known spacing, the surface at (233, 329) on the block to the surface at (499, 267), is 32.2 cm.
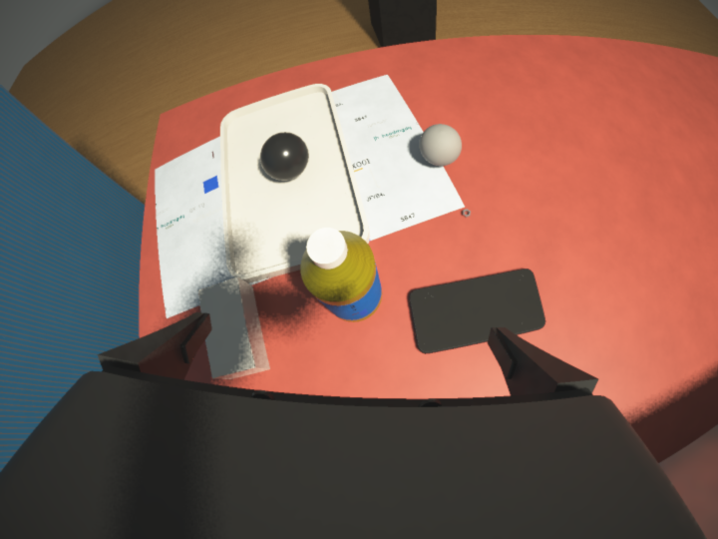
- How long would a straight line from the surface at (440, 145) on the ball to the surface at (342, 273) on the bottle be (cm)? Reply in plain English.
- Straight line: 23 centimetres.
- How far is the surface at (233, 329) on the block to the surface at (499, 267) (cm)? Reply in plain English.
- That's given as 32.2 centimetres.
